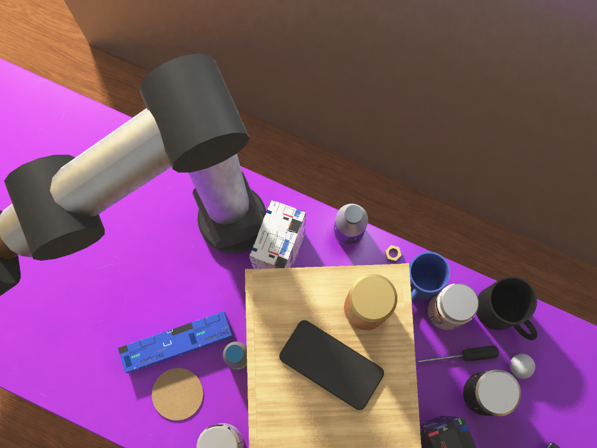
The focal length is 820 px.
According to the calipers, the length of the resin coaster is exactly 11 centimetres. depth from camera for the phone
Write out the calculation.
Actual size ≈ 14.5 cm
Opposite edges: (289, 338), (373, 391)
Apparent size = √((373 − 289)² + (391 − 338)²) = 99 px
Distance from the camera = focal length × actual size ÷ apparent size = 820 × 14.5 ÷ 99 = 120.1 cm
